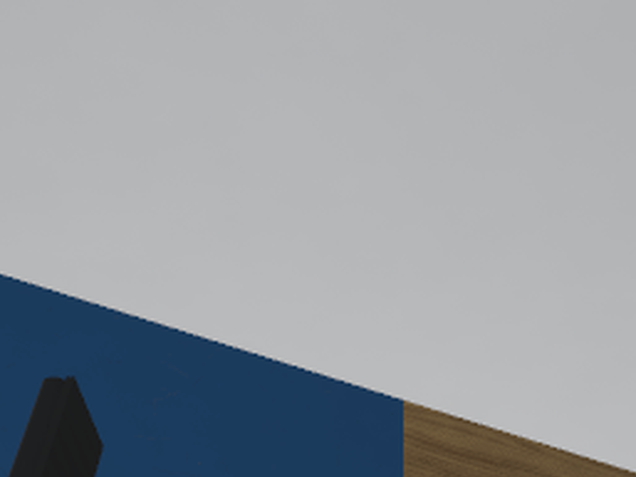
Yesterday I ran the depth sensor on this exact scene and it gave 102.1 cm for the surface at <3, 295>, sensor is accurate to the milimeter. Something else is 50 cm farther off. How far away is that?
That comes to 152.1 cm.
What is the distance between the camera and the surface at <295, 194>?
Depth: 48.2 cm.
